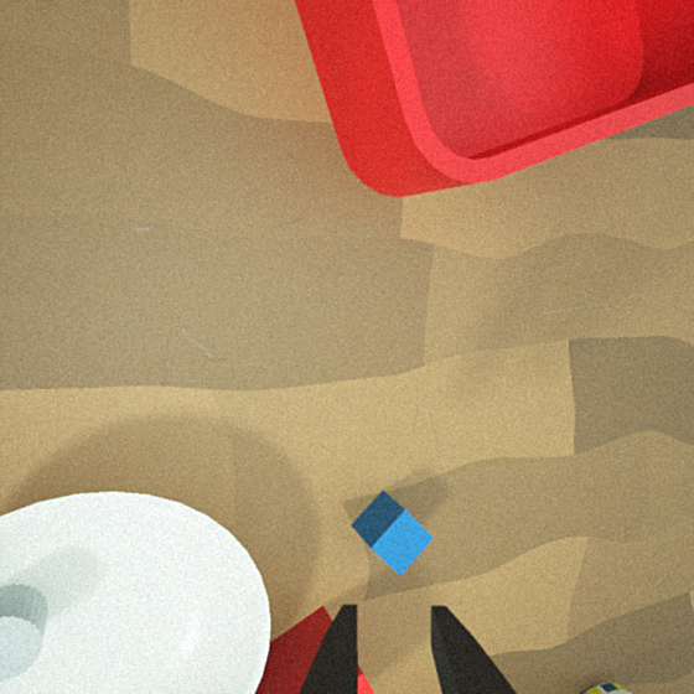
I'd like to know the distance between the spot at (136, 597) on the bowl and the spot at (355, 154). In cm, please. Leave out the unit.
16.5
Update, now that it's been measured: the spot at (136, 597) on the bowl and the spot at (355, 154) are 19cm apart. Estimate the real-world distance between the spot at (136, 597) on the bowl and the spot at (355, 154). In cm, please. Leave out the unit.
19
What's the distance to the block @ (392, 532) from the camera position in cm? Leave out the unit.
23.4
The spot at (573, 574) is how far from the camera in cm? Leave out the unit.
31.1
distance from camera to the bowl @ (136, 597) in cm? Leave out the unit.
21.3
